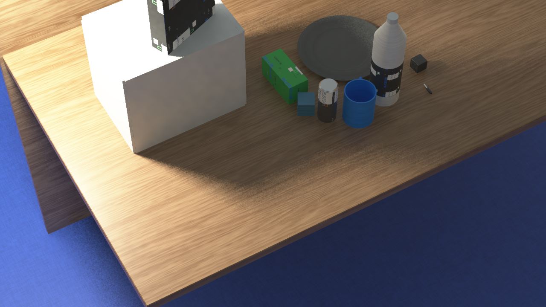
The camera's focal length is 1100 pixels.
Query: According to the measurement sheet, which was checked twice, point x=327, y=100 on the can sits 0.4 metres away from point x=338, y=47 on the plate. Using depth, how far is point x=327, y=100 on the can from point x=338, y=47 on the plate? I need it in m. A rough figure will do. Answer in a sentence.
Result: The 3D distance between point x=327, y=100 on the can and point x=338, y=47 on the plate comes to 0.4 metres.
